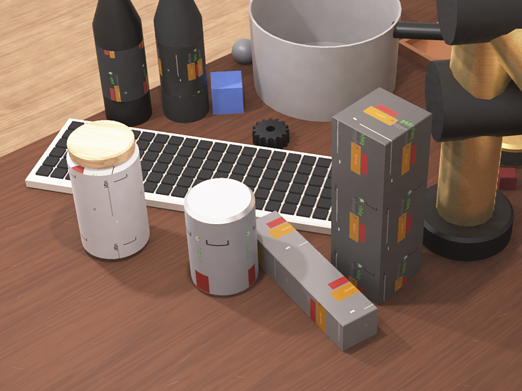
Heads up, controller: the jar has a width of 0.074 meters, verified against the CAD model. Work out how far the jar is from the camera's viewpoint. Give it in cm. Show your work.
Real size = 7.4 cm, as given
Edge pixels: (73, 196), (142, 183)
Apparent size = sqrt((142 - 73)**2 + (196 - 183)**2) = 70 px
Focal length ~ 1110 px
Distance from the camera = focal length * real size / apparent size = 1110 * 7.4 / 70 = 117.3 cm
